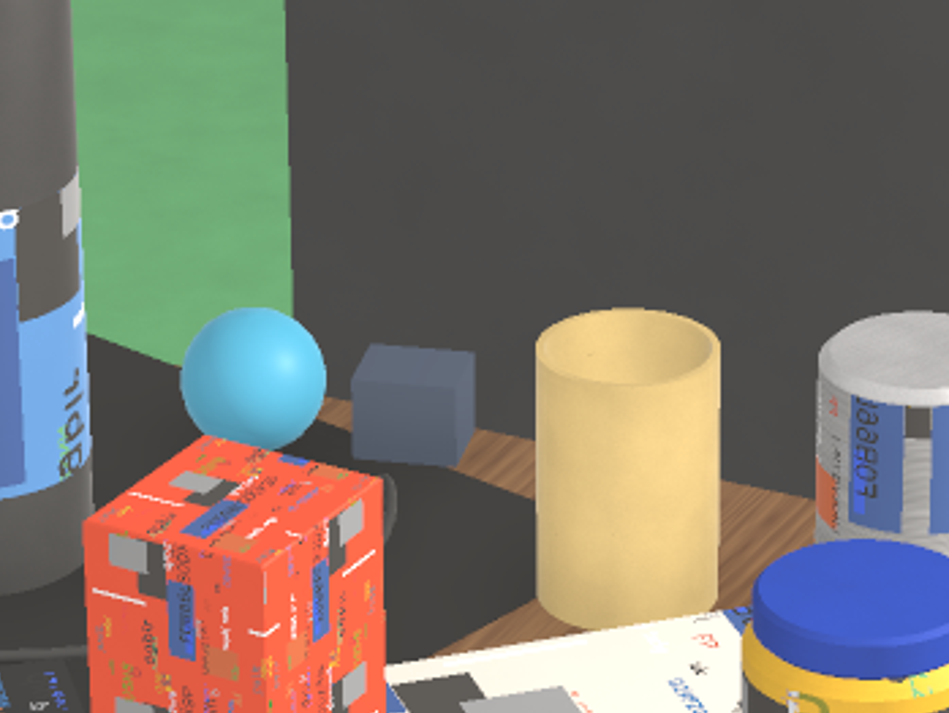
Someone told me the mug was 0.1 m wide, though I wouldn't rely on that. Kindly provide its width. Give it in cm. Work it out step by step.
Distance ≈ 221.6 cm
Opposite edges: (537, 470), (719, 470)
Size in the image = 719 - 537 = 182 px
Focal length ≈ 6050 px
Real size = distance × size in the image / focal length = 221.6 × 182 / 6050 = 6.7 cm
